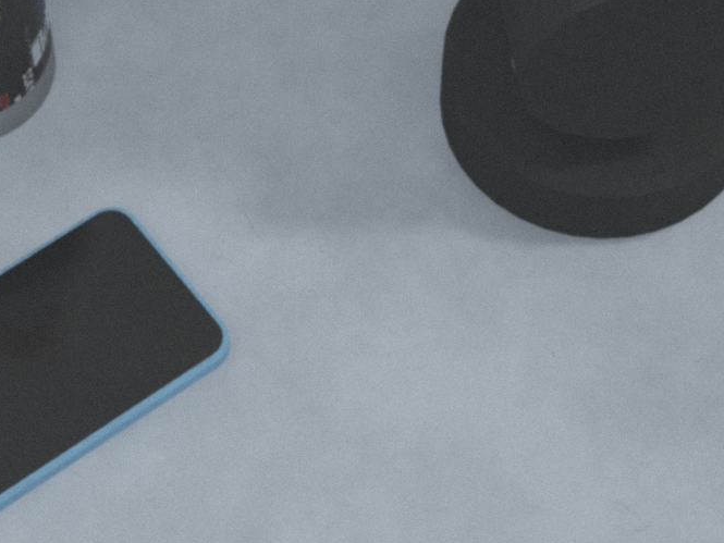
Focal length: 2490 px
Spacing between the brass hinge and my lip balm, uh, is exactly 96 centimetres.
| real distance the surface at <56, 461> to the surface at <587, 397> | 17.6 centimetres |
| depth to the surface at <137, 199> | 86 centimetres |
